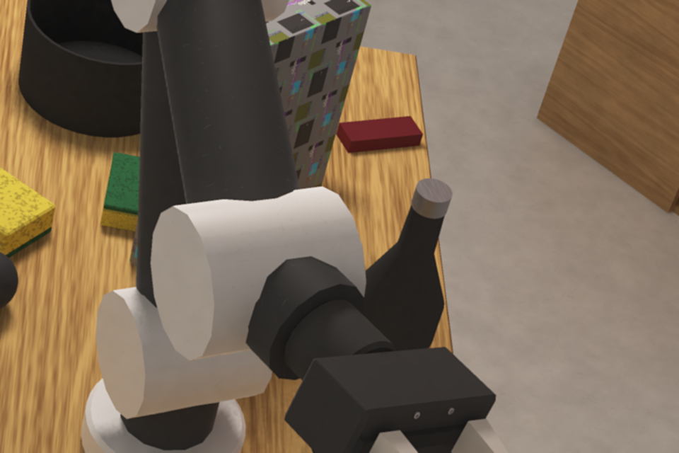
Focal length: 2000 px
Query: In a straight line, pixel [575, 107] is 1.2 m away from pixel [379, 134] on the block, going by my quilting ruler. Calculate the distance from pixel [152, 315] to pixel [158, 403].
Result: I get 0.07 m.
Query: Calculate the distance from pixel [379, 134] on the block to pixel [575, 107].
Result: Straight line: 1.2 m.
